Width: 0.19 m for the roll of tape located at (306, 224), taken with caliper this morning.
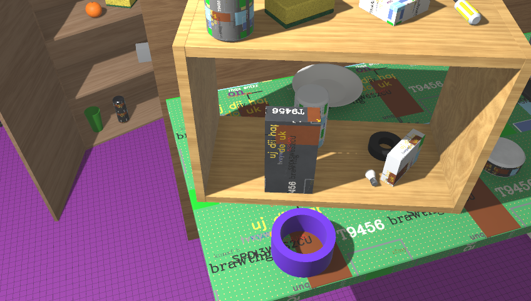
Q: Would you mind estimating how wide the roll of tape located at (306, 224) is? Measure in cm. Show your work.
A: True size ≈ 19.0 cm, as given
There's nothing to calculate: the width is 19.0 cm.
